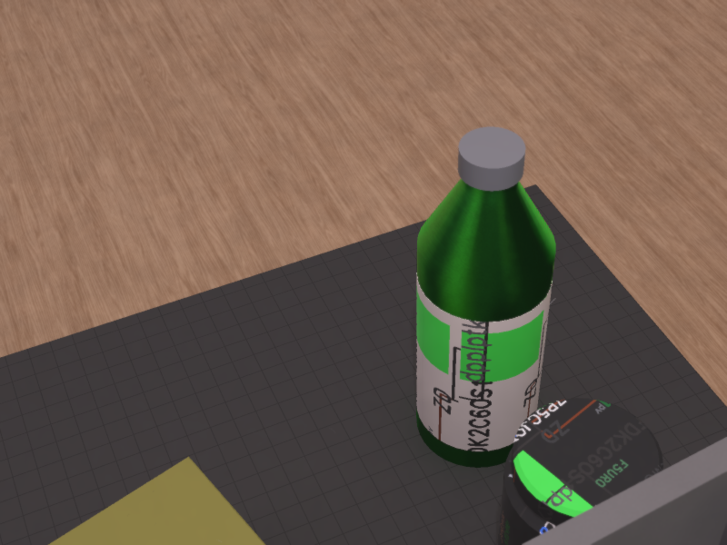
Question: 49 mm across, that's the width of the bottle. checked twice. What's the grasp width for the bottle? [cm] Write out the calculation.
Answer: Actual size ≈ 4.9 cm (your figure)
No estimate is needed, so the answer is 4.9 cm.
